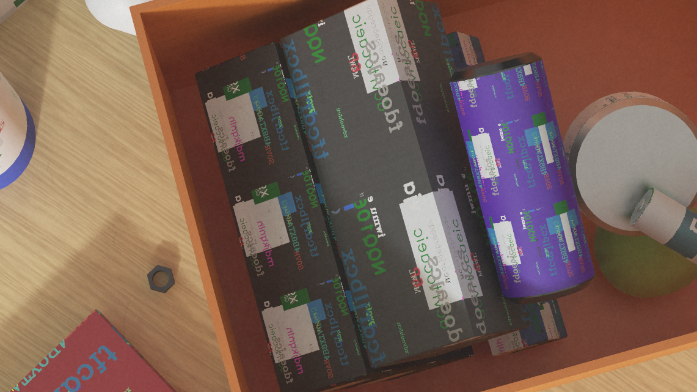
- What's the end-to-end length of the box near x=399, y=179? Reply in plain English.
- The true length of the box near x=399, y=179, not its pixel size, is 8 in.
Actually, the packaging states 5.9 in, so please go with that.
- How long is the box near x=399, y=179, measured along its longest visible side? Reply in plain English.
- The span of the box near x=399, y=179 along its longest direction is 5.9 in.
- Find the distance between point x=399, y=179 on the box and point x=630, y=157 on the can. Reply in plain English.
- From point x=399, y=179 on the box to point x=630, y=157 on the can it is 4.7 in.
